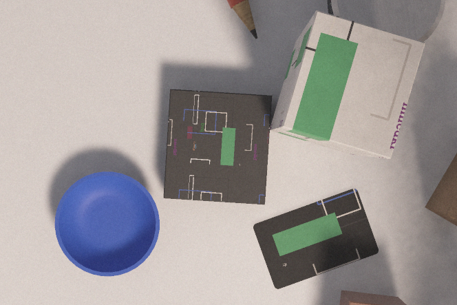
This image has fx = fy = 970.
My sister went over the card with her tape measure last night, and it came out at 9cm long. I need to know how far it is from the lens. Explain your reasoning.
Physical size: about 9.0 cm (your figure)
Opposite edges: (263, 257), (368, 220)
Size in pixels = sqrt((368 - 263)^2 + (257 - 220)^2) = 111 px
Depth = focal length * physical size / size in pixels = 970 * 9.0 / 111 = 78.6 cm
